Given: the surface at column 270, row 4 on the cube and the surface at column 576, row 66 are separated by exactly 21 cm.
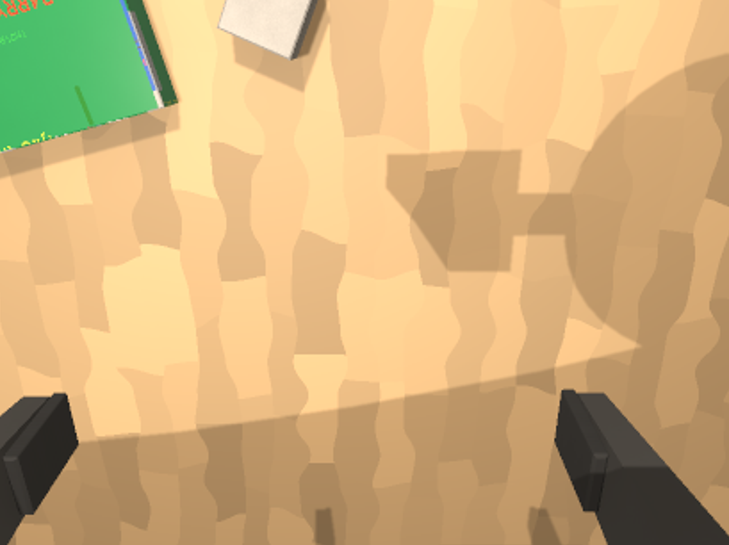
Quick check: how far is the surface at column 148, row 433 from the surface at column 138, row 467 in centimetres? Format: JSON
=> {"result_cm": 3.8}
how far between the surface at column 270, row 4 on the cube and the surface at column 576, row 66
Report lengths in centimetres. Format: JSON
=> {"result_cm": 21}
